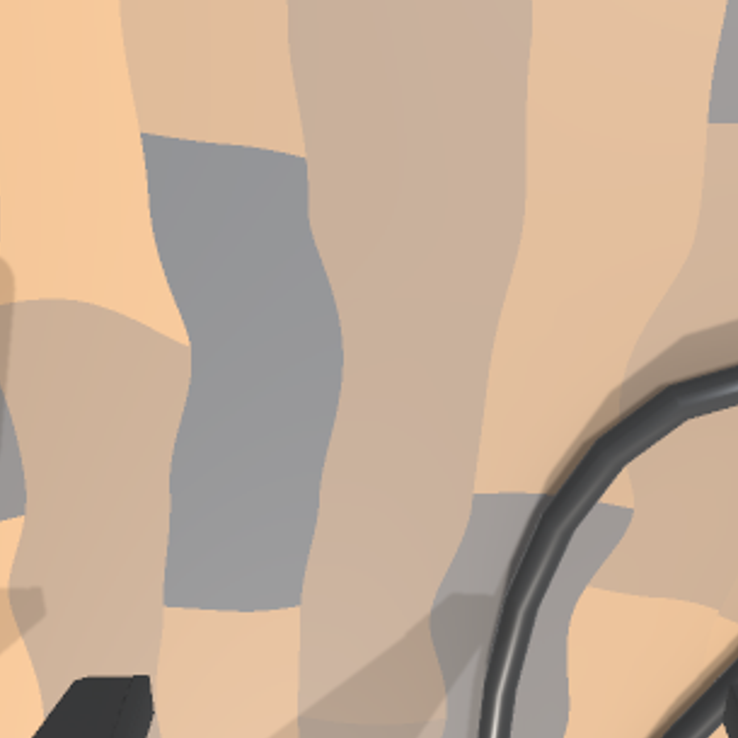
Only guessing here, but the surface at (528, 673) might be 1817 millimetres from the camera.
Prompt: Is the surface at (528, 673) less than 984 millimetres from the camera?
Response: Yes

